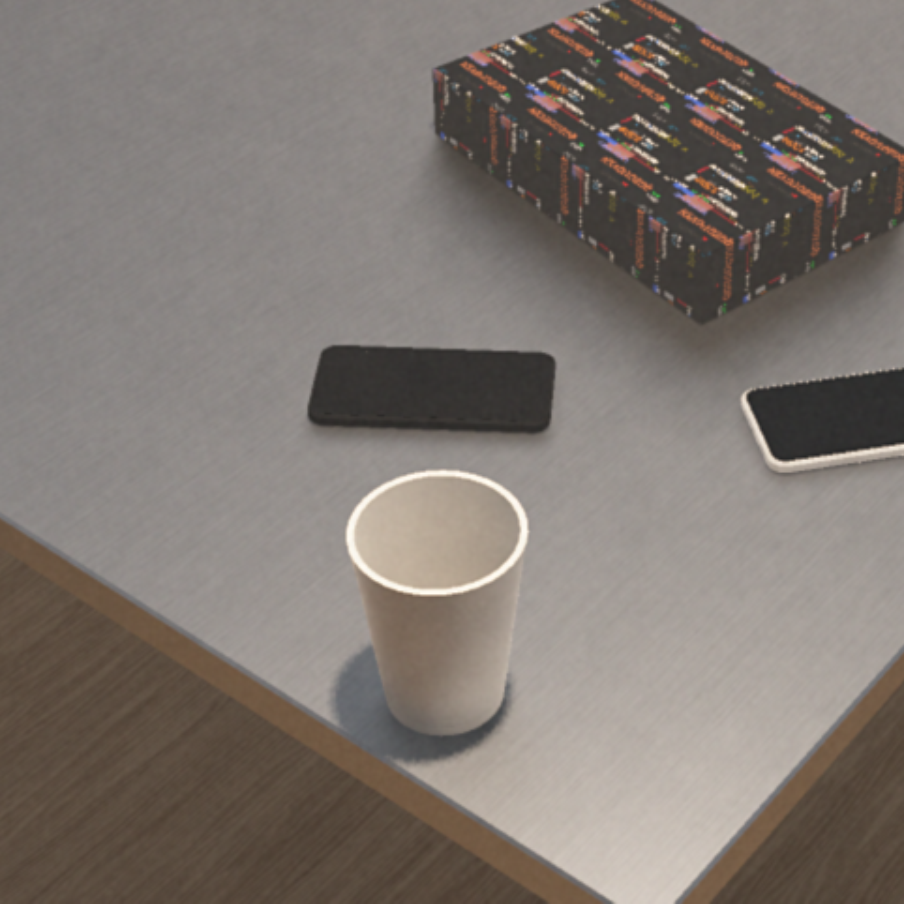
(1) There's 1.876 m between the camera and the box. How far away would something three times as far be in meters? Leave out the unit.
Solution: 5.628
